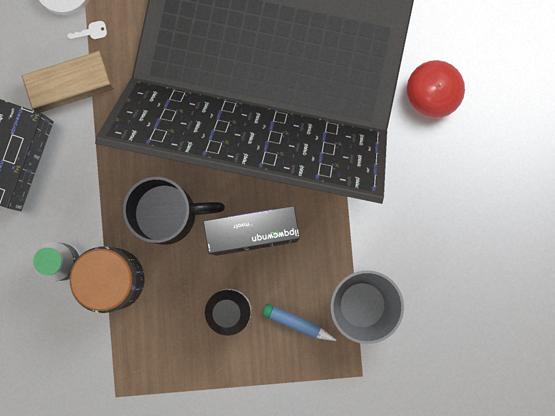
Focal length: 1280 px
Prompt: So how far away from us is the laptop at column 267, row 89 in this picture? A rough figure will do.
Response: 148 cm

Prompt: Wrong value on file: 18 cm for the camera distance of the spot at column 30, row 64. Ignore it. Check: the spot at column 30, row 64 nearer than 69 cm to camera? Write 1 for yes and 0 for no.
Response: 0

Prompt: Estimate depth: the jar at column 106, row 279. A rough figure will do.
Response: 137 cm

